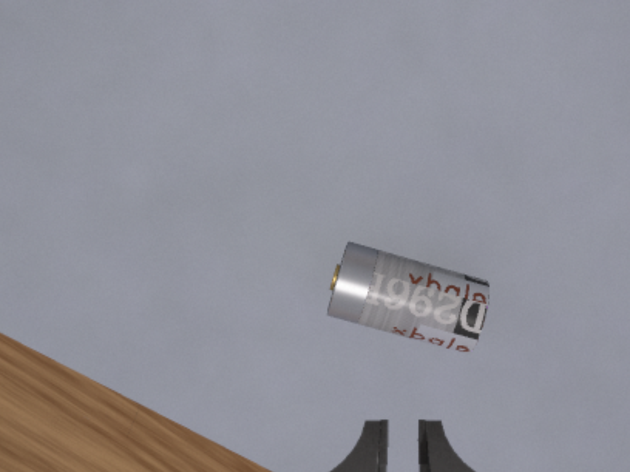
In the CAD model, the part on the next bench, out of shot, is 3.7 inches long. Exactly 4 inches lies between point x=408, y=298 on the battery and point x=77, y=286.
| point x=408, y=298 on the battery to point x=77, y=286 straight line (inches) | 4 |
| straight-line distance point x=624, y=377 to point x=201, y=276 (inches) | 5.3 |
